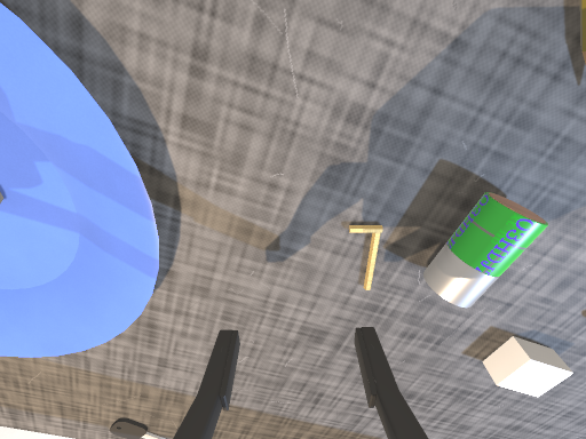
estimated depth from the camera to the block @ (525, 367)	17 cm
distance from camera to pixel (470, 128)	12 cm
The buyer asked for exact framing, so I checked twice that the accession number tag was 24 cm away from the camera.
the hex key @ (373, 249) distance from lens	15 cm
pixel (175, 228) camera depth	15 cm
